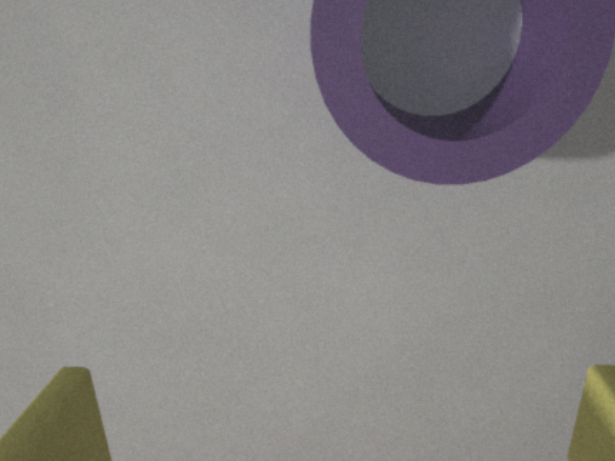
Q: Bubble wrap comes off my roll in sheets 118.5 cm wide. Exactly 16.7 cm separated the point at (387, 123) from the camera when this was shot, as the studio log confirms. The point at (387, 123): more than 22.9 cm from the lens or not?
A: no
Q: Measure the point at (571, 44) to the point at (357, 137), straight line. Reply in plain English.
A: The Euclidean distance from the point at (571, 44) to the point at (357, 137) measures 7.2 cm.
